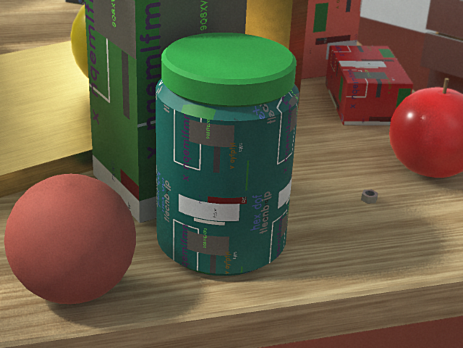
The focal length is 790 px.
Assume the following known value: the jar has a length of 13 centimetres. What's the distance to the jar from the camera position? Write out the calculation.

Actual span ≈ 13.0 cm, as given
Opposite edges: (227, 32), (227, 275)
Span in pixels = 275 - 32 = 243 px
Depth = focal length · actual span / span in pixels = 790 · 13.0 / 243 = 42.3 cm
